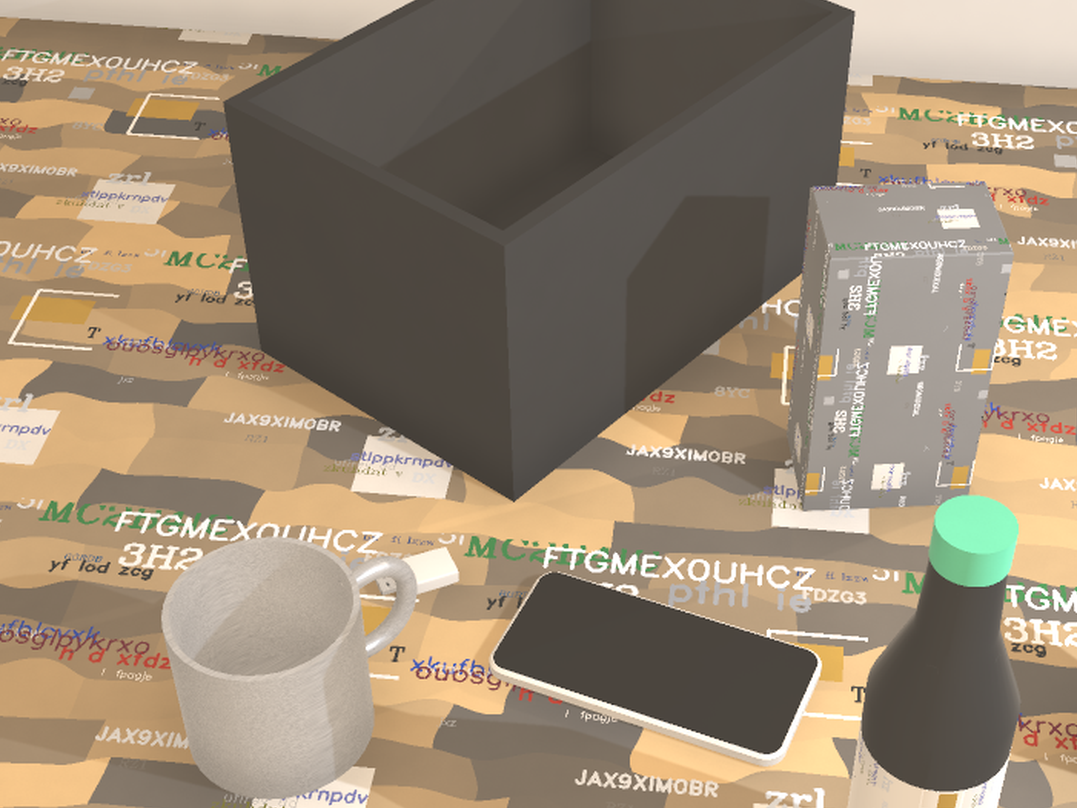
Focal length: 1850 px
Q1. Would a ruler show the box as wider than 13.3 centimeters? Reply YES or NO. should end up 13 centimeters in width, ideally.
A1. NO

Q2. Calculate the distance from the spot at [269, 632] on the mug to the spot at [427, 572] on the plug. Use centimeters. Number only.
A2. 9

